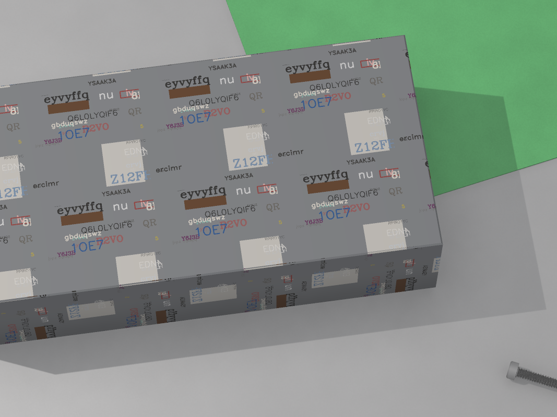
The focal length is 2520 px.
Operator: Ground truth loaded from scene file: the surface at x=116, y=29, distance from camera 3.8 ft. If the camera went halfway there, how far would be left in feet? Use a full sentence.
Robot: Going by the figure you gave, it's 1.9 ft.
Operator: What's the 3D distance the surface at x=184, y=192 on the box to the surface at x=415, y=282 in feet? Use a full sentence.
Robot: The distance from the surface at x=184, y=192 on the box to the surface at x=415, y=282 is 0.4 ft.
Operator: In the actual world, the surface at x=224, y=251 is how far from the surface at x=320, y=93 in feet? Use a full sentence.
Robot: The surface at x=224, y=251 and the surface at x=320, y=93 are 0.3 ft apart.
